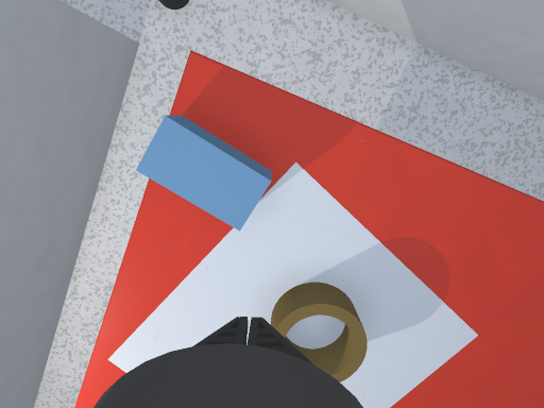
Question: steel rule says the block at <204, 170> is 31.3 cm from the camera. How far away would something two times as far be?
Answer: 62.6 cm

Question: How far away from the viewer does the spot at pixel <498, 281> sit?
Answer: 40.8 cm

